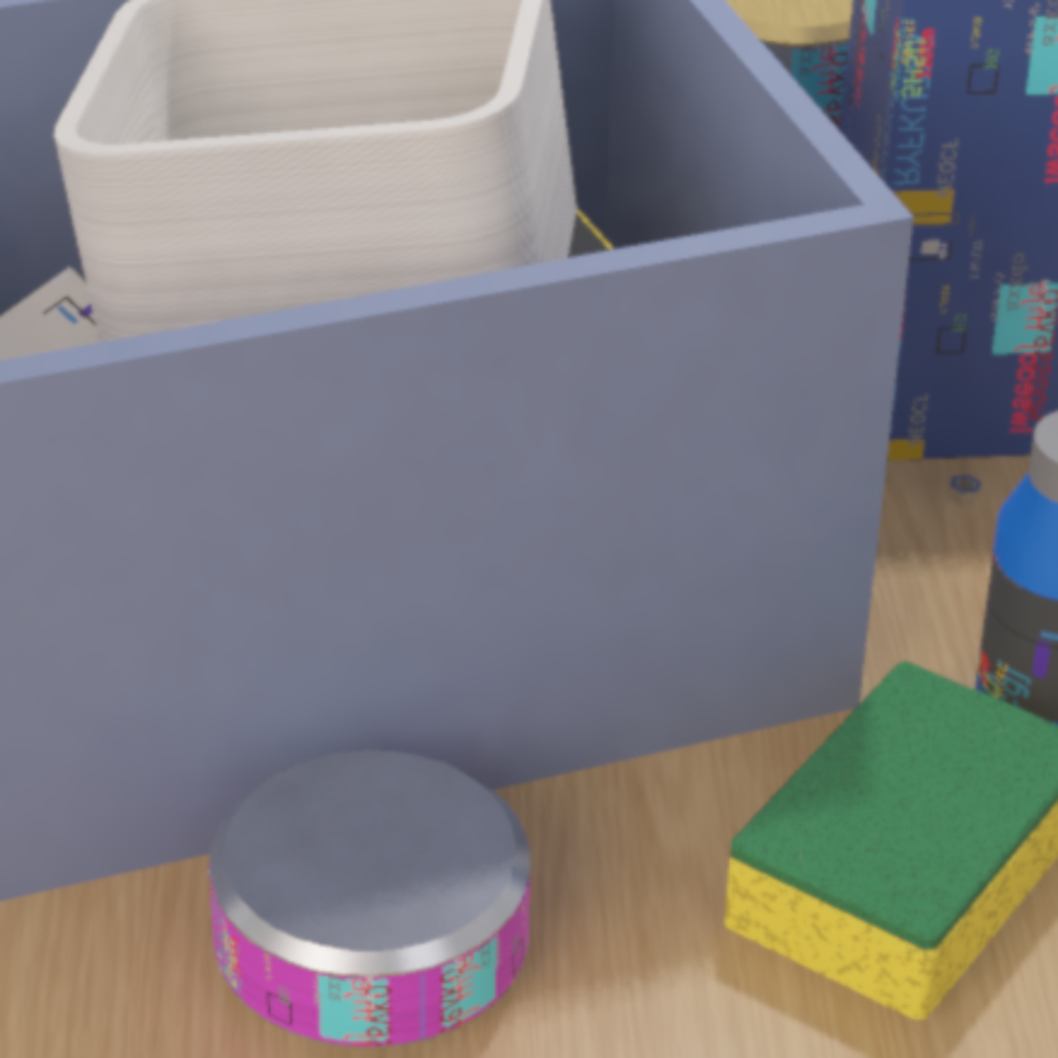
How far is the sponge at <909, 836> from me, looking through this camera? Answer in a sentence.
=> I'd say 82 cm.
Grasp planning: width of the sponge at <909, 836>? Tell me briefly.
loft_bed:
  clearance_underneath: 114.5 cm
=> About 6.7 cm.
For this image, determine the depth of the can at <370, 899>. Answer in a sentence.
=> It's about 79.6 cm away.
